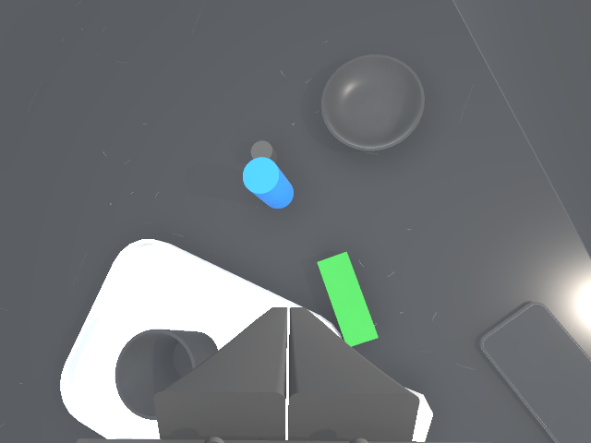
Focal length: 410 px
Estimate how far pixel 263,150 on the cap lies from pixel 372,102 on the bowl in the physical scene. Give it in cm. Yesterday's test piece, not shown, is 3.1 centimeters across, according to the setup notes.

It's about 13.4 centimeters.

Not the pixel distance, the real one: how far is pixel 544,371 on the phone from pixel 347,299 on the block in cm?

Close to 19.5 centimeters.

